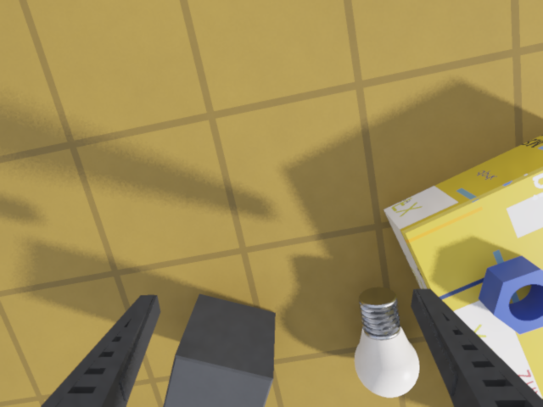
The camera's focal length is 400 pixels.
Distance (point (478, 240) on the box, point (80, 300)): 15 centimeters
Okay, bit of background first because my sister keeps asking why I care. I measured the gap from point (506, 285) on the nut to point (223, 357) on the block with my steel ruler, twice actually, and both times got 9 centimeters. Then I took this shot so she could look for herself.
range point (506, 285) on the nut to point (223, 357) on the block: 9 centimeters
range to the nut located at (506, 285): 12 centimeters
